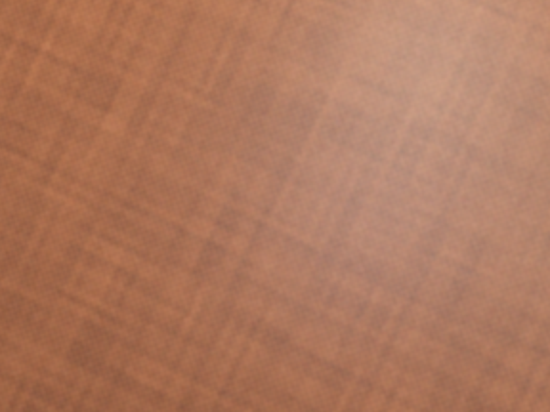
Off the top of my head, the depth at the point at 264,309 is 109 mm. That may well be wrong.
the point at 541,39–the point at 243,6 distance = 108 mm
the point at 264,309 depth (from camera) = 288 mm
